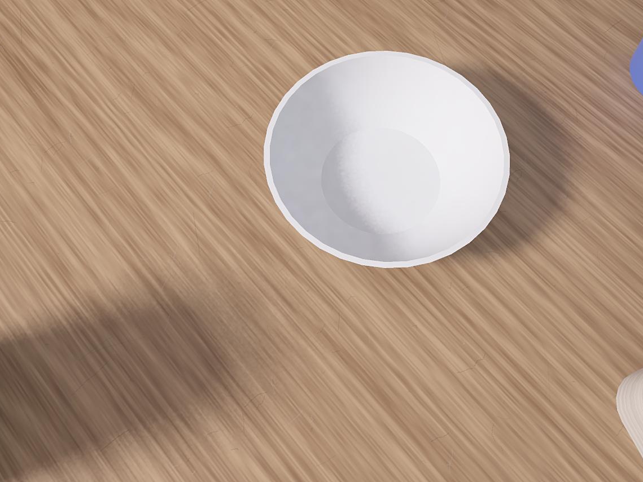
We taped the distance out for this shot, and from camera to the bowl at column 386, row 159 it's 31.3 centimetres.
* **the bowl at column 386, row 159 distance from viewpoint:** 31.3 centimetres
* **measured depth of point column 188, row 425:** 26.8 centimetres
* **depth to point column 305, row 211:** 28.7 centimetres
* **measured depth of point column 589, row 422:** 26.7 centimetres
